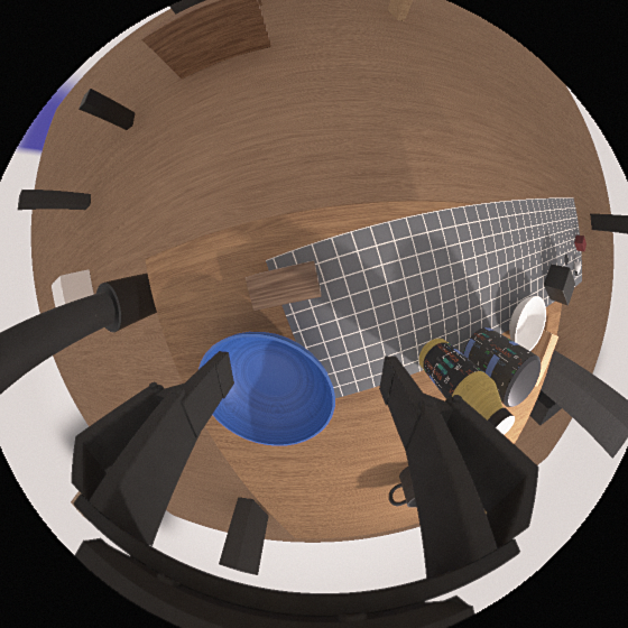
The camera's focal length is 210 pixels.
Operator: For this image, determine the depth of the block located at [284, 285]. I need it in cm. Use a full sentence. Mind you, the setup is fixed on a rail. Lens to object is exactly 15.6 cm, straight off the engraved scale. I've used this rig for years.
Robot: The distance from the camera to the block located at [284, 285] is 15.6 cm.
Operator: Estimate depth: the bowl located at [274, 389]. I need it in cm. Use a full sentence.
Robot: Along the camera's viewing axis, the bowl located at [274, 389] is 20.2 cm out.
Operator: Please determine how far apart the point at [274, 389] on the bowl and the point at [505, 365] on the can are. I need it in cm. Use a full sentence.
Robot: The segment joining the point at [274, 389] on the bowl and the point at [505, 365] on the can has a length of 22 cm.
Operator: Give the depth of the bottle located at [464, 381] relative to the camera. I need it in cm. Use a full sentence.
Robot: The z-distance from the camera to the bottle located at [464, 381] is 12 cm.
